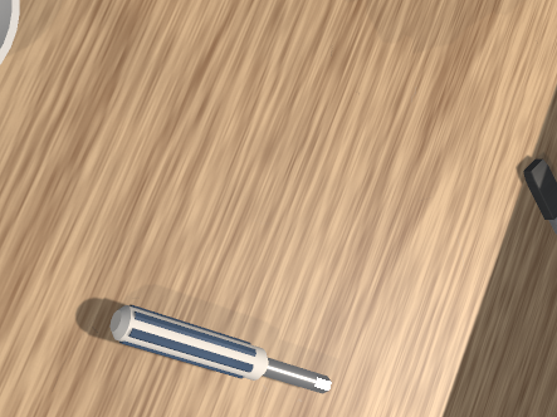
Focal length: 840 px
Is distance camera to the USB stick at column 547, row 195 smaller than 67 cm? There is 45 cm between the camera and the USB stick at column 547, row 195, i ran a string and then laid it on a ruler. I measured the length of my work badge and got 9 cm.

yes

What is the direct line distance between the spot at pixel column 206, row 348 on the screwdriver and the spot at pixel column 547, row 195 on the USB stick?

approximately 22 cm

